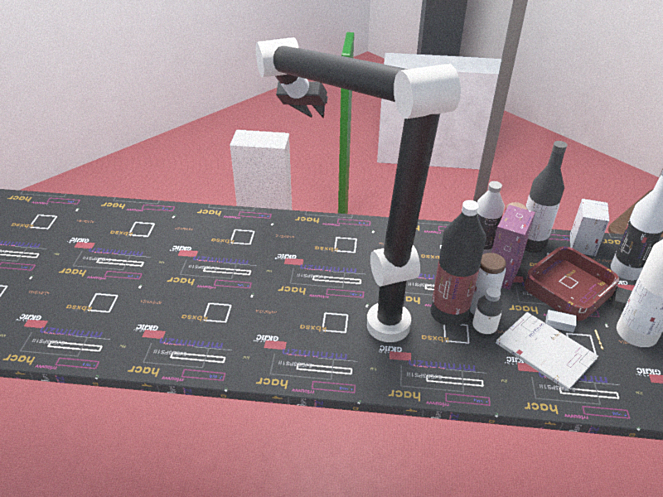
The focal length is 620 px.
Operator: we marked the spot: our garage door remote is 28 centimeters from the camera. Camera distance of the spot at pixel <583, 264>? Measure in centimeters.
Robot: Around 153.7 centimeters.
